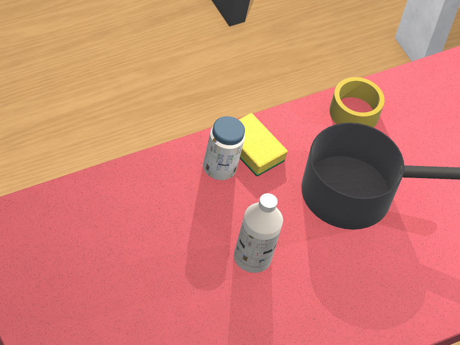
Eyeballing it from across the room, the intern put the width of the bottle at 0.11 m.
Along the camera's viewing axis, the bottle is 3.13 m out.
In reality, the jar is 0.06 m wide.
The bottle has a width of 0.06 m.
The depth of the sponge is 3.35 m.
